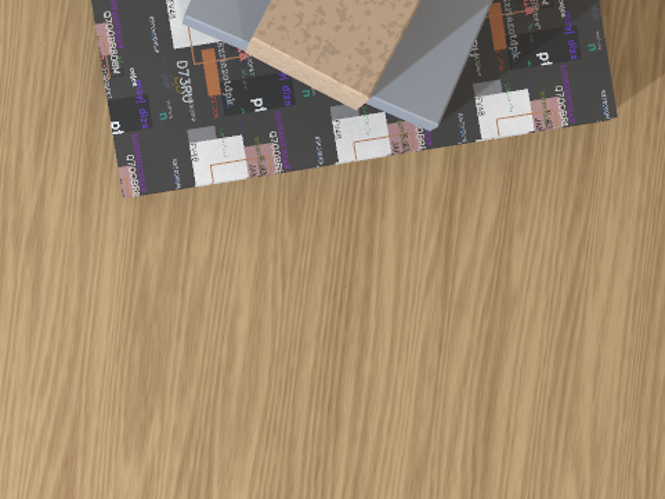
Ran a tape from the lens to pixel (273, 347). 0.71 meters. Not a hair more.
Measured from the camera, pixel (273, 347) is 0.71 meters away.
